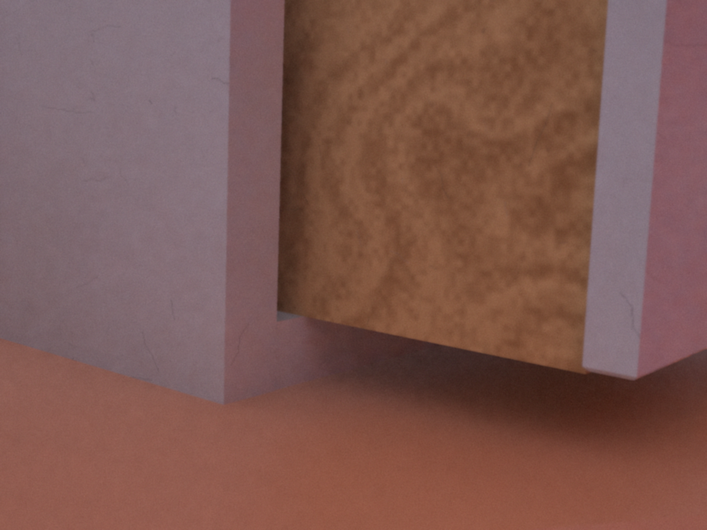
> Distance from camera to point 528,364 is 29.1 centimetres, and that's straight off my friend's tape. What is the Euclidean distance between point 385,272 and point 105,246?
7.6 centimetres
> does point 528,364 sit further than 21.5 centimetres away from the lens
yes
